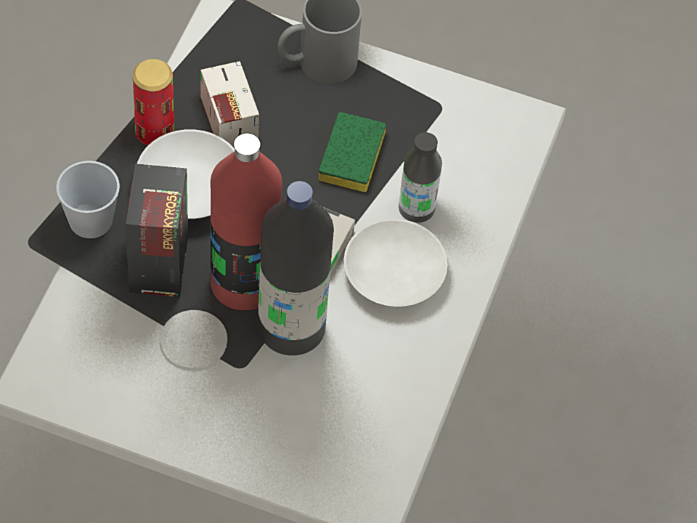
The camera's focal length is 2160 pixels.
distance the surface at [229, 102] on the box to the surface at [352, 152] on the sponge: 0.18 m
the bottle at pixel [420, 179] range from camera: 2.83 m
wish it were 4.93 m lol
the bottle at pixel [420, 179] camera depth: 2.83 m
